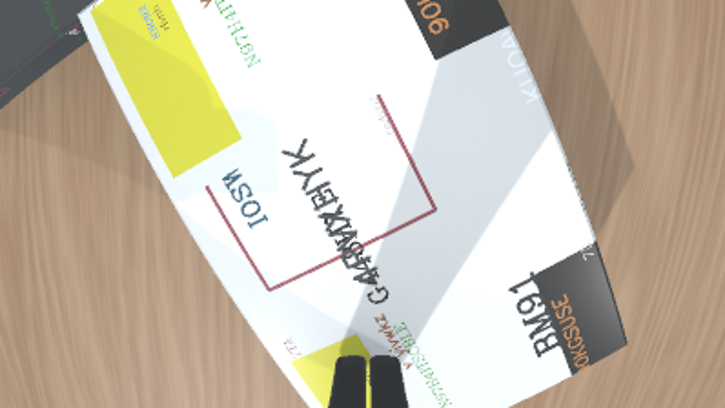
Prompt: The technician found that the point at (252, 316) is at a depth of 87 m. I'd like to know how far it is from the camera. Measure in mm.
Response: About 87mm, going by the photo. Is 87 m a typo?

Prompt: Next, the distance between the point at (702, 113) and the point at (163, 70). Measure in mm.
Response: 132mm

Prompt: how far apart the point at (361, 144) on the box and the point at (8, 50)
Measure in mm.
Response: 91mm

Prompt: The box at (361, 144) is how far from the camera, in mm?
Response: 78mm

